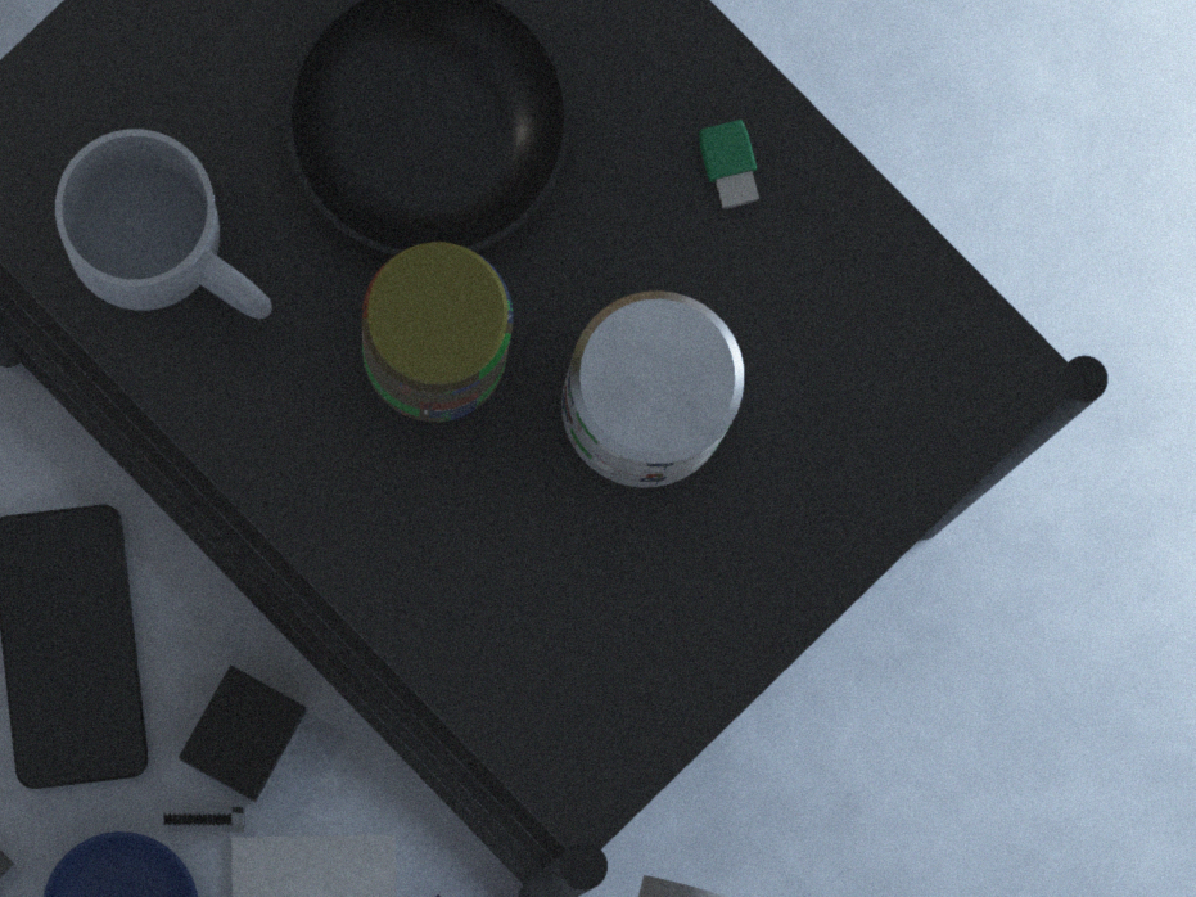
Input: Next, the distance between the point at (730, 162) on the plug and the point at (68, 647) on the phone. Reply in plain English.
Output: The distance is about 0.79m.
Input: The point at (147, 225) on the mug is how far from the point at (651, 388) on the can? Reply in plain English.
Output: It's about 0.26m.
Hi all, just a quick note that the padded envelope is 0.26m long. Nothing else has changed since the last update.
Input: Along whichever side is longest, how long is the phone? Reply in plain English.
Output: Approximately 0.16m.
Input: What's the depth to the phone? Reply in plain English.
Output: The phone sits about 2.96m away.
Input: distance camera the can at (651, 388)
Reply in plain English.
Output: Somewhere near 2.18m.
